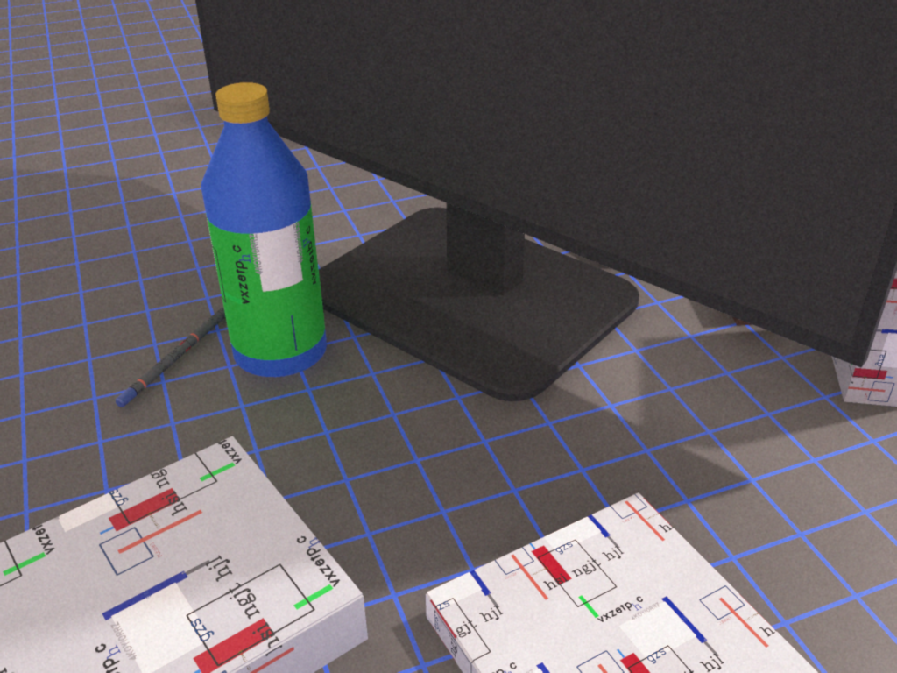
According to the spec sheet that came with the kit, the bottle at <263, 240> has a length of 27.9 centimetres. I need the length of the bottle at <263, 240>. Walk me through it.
Actual size ≈ 27.9 cm (your figure)
So the length is 27.9 cm.
